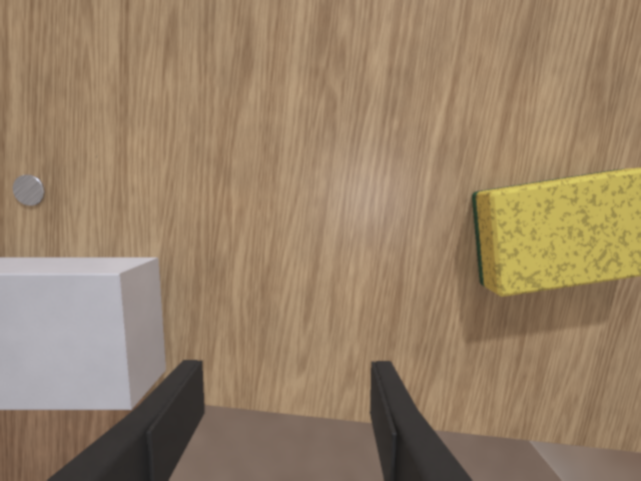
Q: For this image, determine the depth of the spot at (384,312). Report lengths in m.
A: about 0.242 m
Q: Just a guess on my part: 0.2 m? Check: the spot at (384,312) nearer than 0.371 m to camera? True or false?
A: true
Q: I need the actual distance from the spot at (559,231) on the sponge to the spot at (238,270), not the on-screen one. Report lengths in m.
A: about 0.201 m
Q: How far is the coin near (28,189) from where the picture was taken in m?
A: about 0.228 m
